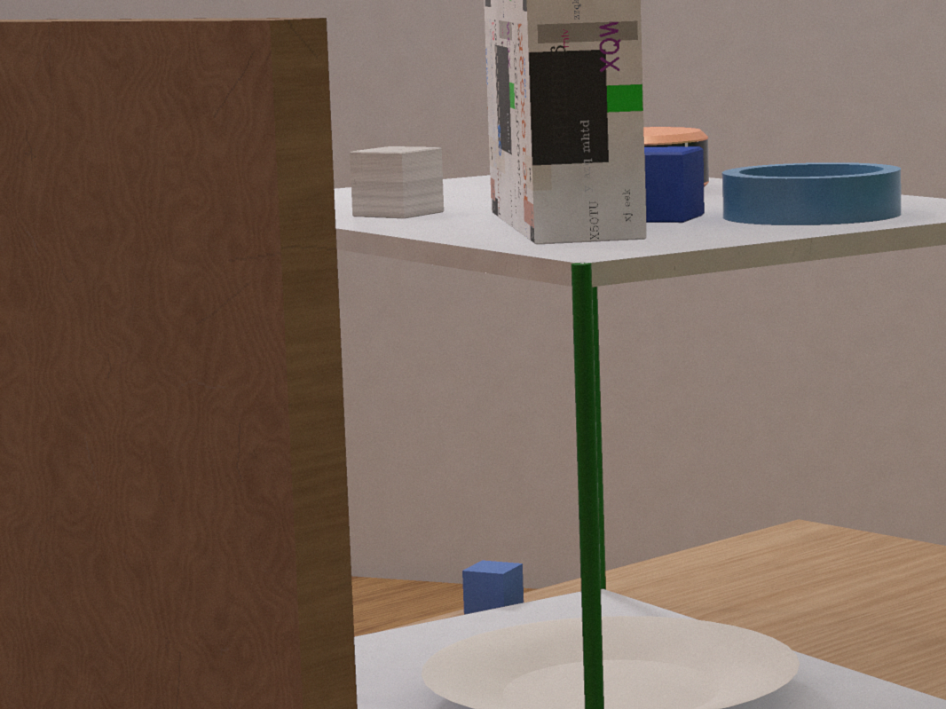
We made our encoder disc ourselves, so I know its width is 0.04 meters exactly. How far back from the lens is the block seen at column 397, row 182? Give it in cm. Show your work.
True size ≈ 5.0 cm
Edge pixels: (351, 184), (442, 180)
Size in pixels = sqrt((442 - 351)^2 + (184 - 180)^2) = 91 px
Focal length ≈ 2530 px
Distance from the camera = focal length * true size / size in pixels = 2530 * 5.0 / 91 = 139.0 cm
